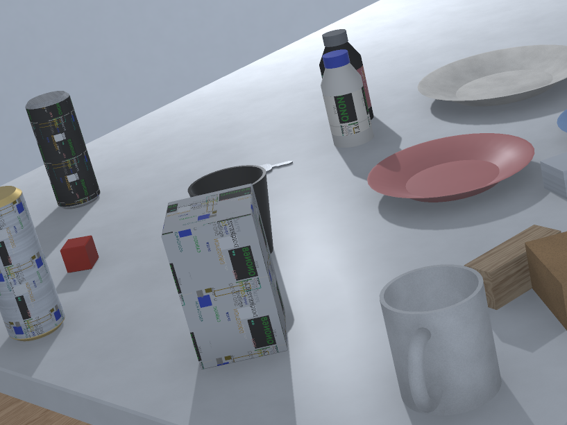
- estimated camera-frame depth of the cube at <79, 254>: 1105 mm
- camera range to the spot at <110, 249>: 1149 mm
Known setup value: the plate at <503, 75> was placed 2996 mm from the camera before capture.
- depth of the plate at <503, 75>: 2996 mm
